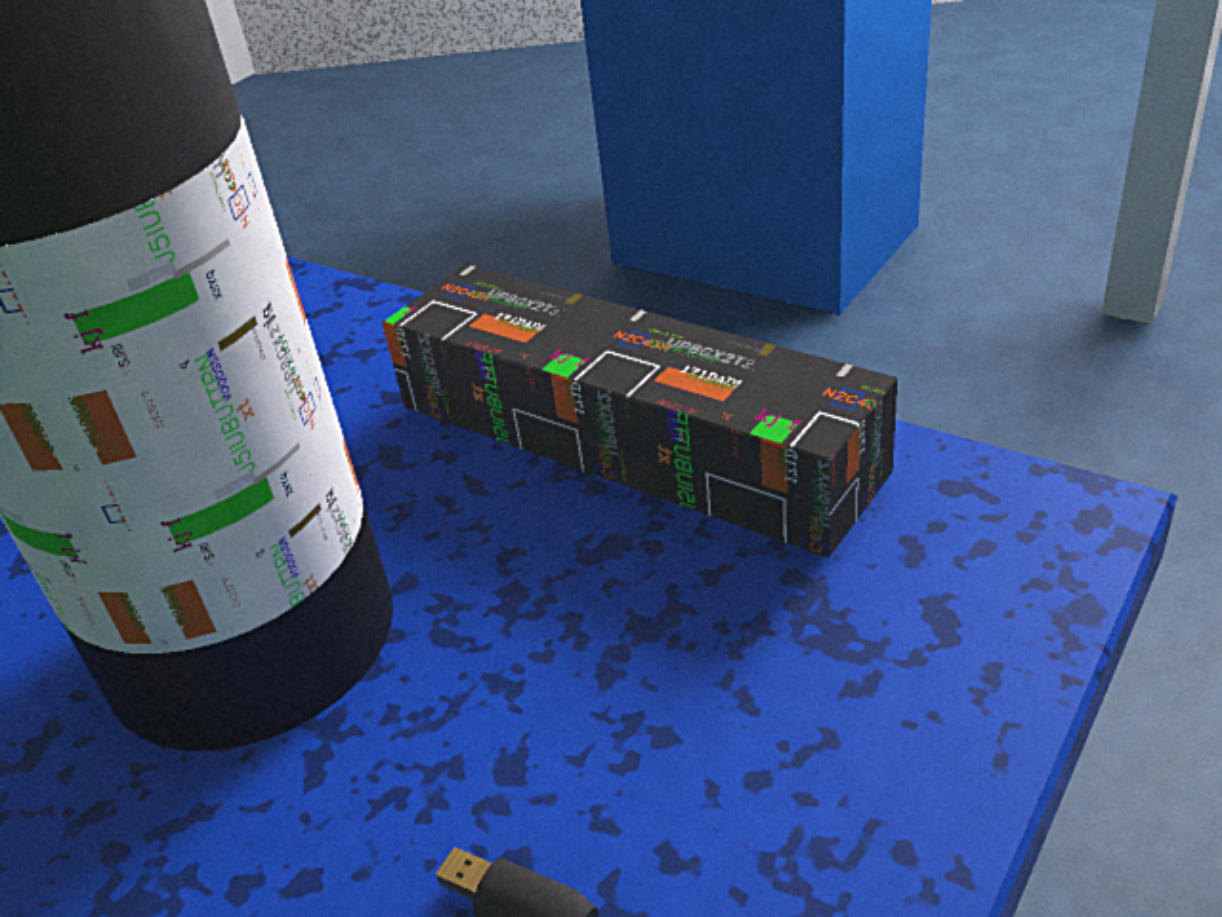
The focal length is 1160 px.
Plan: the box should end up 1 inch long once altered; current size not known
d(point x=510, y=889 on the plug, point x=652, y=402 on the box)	6 inches.
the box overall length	7 inches.
